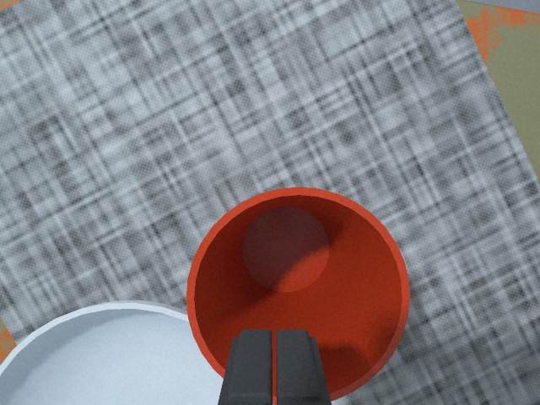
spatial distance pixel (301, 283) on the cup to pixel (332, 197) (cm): 11.6
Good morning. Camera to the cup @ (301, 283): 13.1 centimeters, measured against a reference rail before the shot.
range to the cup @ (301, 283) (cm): 13.1
